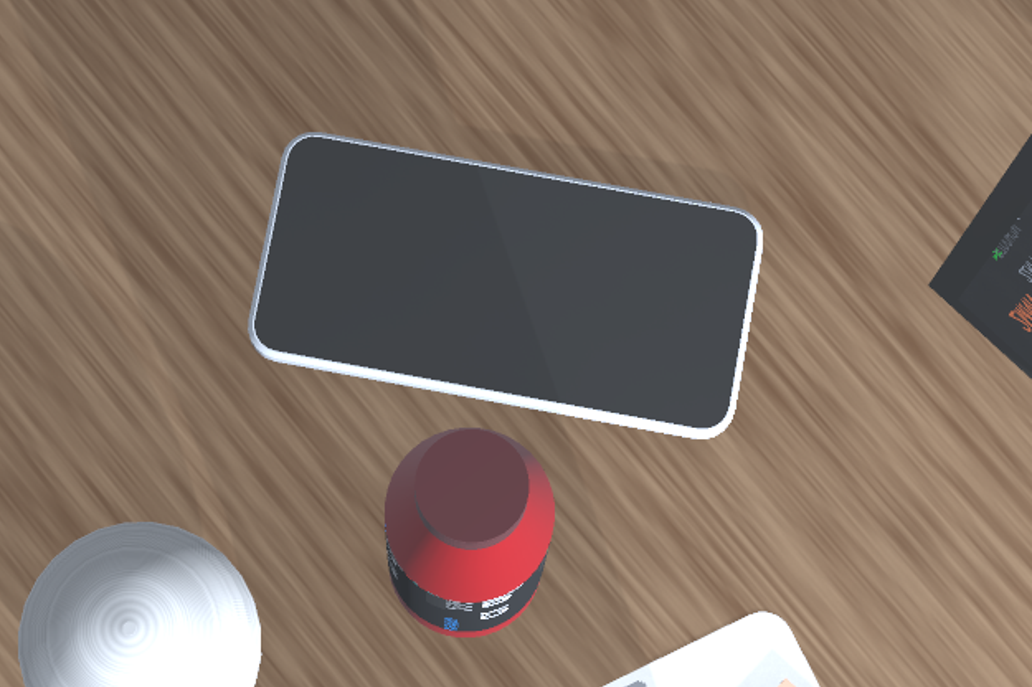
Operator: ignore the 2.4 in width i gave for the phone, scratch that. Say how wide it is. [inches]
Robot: 2.9
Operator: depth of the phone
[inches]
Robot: 37.8
